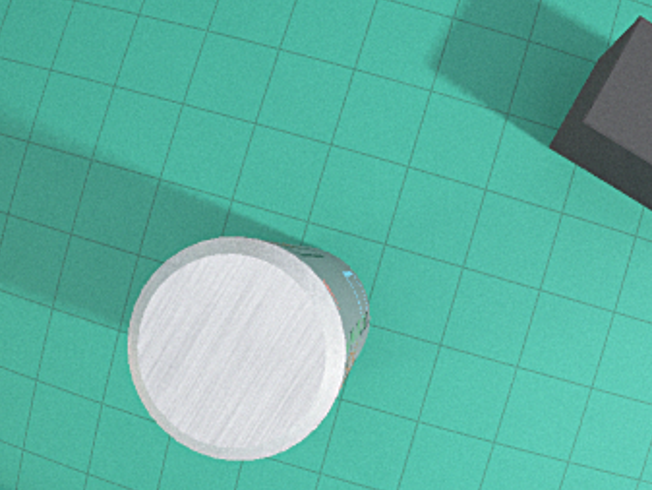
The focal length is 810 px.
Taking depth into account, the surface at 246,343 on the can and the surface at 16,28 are 9 inches apart.
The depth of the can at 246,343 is 7 inches.
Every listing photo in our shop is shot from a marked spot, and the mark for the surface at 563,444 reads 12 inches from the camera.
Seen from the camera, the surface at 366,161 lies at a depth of 12 inches.
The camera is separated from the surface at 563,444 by 12 inches.
